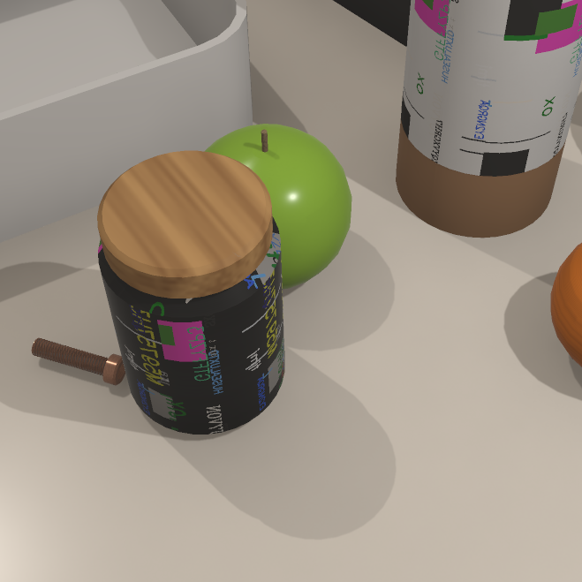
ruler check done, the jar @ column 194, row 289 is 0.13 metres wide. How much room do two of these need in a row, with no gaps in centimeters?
26
